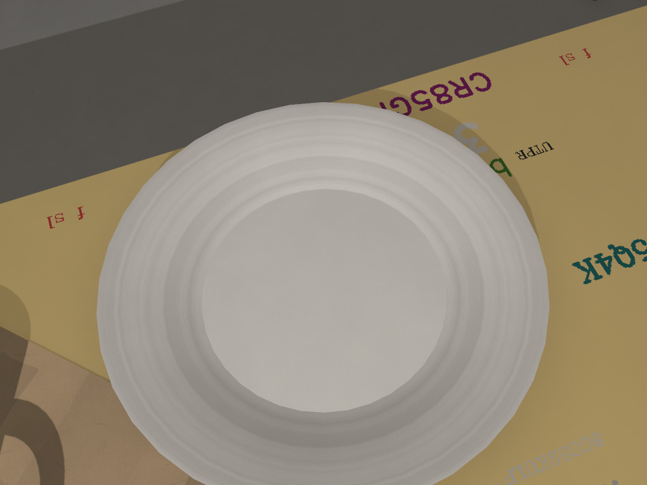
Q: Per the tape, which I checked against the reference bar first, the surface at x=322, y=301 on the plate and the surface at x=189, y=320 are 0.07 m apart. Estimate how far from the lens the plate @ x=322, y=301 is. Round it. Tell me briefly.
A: 0.36 m from the camera.
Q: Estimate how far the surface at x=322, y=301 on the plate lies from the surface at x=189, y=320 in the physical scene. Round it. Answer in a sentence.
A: The answer is 0.07 m.
